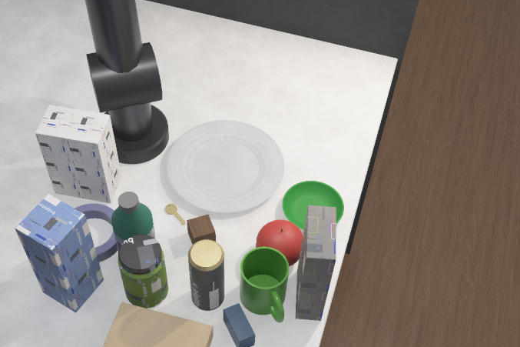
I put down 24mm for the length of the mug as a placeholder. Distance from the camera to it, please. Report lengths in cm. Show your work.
Real size ≈ 10.6 cm
Endpoints: (259, 314), (266, 247)
Apparent size = √((266 - 259)² + (314 - 247)²) = 67 px
Focal length ≈ 710 px
Distance from the camera = focal length · real size / apparent size = 710 · 10.6 / 67 = 112.3 cm
